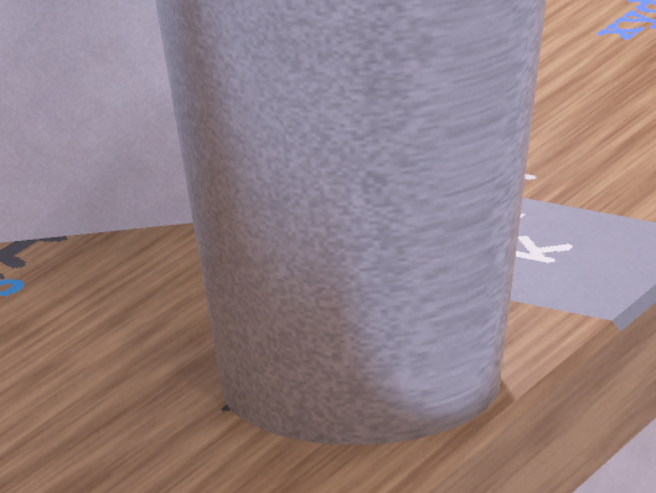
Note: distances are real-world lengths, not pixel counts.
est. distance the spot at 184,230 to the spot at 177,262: 1.8 centimeters
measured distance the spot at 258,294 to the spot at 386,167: 3.8 centimeters
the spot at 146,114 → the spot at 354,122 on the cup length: 13.1 centimeters
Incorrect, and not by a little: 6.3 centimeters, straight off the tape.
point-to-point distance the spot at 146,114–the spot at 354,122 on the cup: 6.3 centimeters
